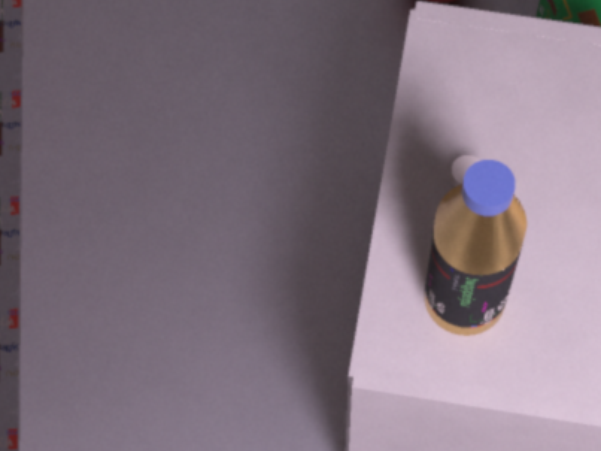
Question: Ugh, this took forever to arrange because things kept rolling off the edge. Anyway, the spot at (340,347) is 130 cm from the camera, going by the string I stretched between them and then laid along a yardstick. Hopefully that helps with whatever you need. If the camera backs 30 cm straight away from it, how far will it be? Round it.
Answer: 160 cm

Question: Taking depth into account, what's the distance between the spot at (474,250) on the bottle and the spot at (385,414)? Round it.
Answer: approximately 19 cm

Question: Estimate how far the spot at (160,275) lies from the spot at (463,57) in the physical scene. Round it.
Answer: approximately 34 cm

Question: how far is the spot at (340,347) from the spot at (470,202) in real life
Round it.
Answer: approximately 42 cm

